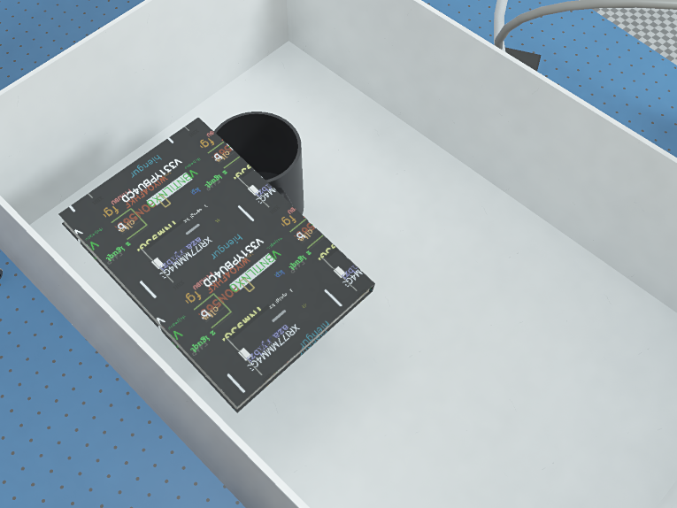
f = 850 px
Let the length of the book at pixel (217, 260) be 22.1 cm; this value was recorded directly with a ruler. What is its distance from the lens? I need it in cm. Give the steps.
True size = 22.1 cm (as stated)
Opposite edges: (133, 162), (307, 350)
Apparent size = sqrt((307 - 133)^2 + (350 - 162)^2) = 256 px
Distance from the camera = focal length * true size / apparent size = 850 * 22.1 / 256 = 73.4 cm
